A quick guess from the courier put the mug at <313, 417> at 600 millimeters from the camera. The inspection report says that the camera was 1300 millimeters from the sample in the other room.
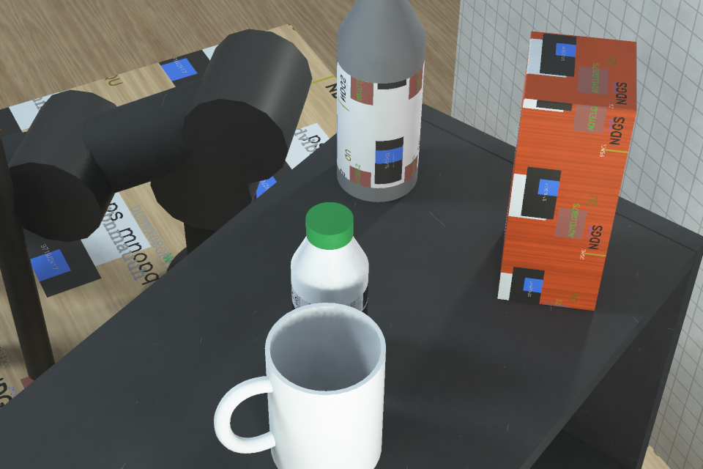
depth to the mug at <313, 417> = 761 millimeters
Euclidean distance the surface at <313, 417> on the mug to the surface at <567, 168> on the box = 238 millimeters
